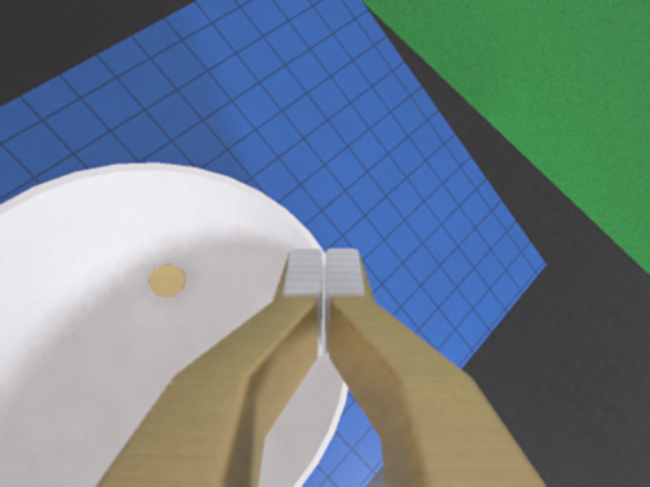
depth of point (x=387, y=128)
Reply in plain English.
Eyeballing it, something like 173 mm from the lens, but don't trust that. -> Seen from the camera, point (x=387, y=128) lies at a depth of 229 mm.
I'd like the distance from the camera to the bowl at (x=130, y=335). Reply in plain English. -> The camera sees the bowl at (x=130, y=335) at a depth of 171 mm.
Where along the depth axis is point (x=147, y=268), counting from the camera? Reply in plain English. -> Relative to the camera, point (x=147, y=268) sits at a depth of 172 mm.
